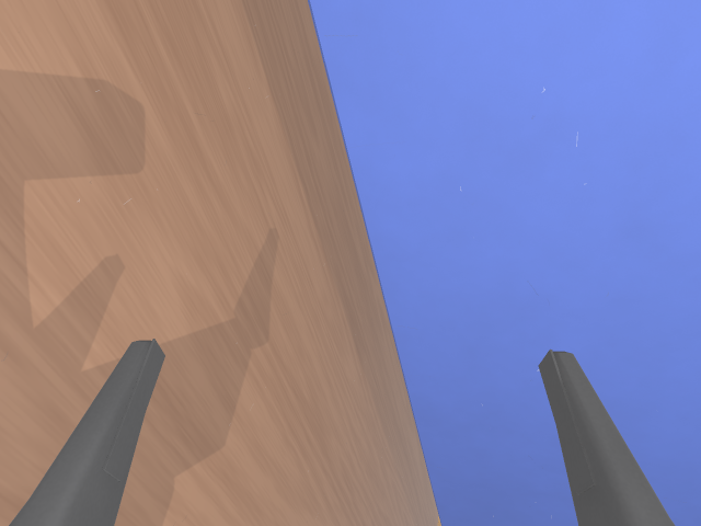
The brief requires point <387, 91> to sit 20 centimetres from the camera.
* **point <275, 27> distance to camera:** 40.5 centimetres
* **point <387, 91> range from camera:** 25.5 centimetres
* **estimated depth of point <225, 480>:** 31.5 centimetres
